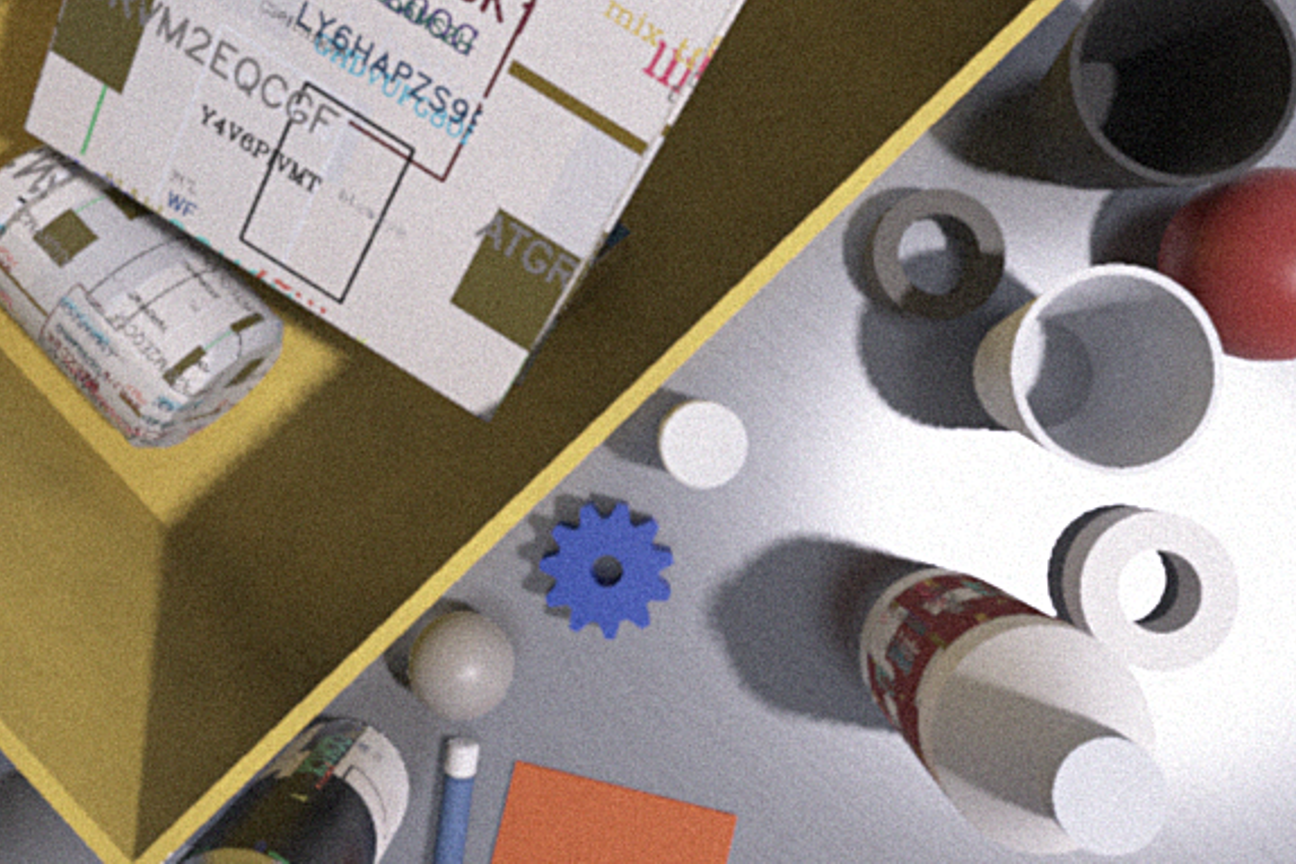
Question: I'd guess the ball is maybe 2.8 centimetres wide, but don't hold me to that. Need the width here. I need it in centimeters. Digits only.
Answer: 3.8

